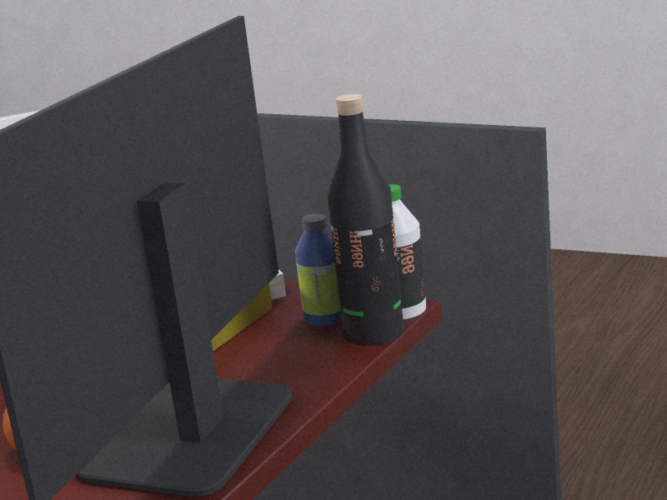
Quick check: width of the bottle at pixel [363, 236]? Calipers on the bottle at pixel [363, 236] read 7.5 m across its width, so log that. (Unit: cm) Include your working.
7.5 m can't be right, so I'll go by the picture.
Depth ≈ 136.9 cm
Edge pixels: (330, 223), (393, 216)
Size in the image = √((393 - 330)² + (223 - 216)²) = 63 px
Focal length ≈ 1150 px
Real size = depth × size in the image / focal length = 136.9 × 63 / 1150 = 7.5 cm
